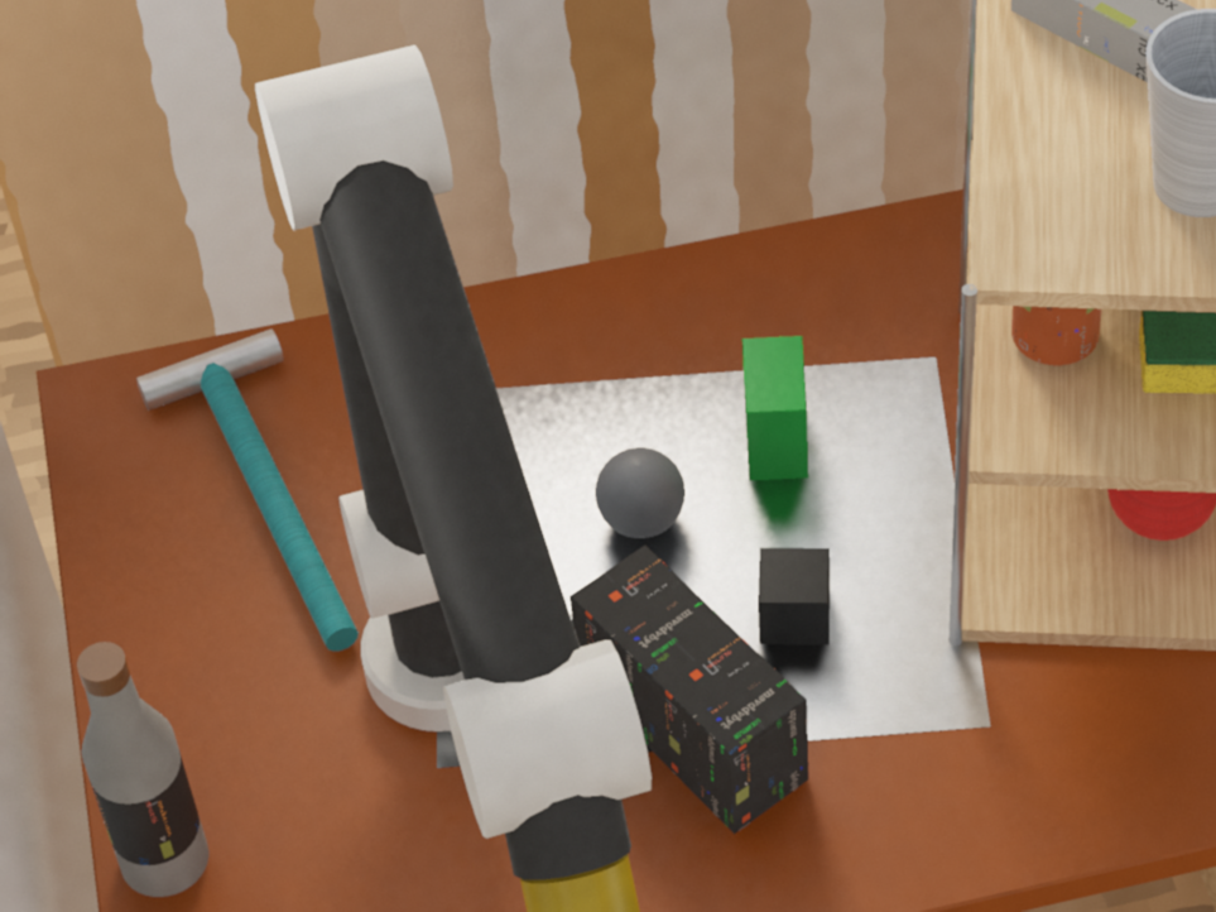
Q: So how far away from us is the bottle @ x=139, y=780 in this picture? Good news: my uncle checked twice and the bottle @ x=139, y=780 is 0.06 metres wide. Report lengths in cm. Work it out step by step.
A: Real size ≈ 6.0 cm (as stated)
Edges: (90, 783), (179, 753)
Size in pixels = √((179 - 90)² + (783 - 753)²) = 94 px
Focal length ≈ 3020 px
Distance = focal length · real size / size in pixels = 3020 · 6.0 / 94 = 192.8 cm
